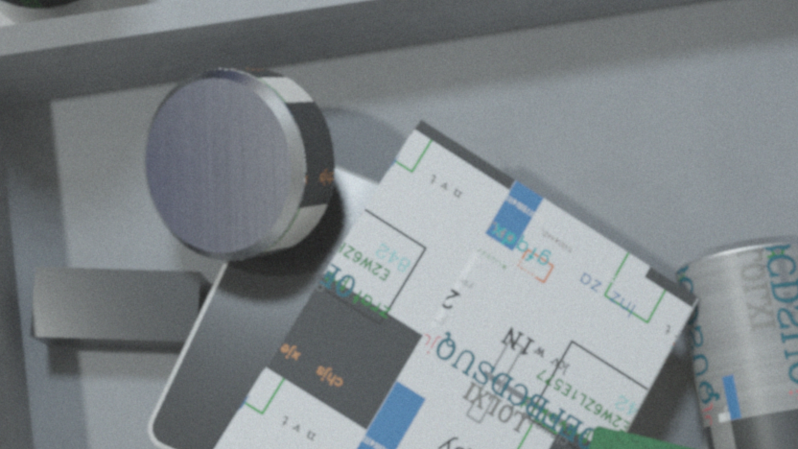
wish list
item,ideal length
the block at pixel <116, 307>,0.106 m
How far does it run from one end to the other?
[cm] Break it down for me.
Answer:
Distance ≈ 75.2 cm
Edge pixels: (32, 305), (200, 311)
Apparent size = √((200 - 32)² + (311 - 305)²) = 168 px
Focal length ≈ 1620 px
Actual size = distance × apparent size / focal length = 75.2 × 168 / 1620 = 7.8 cm
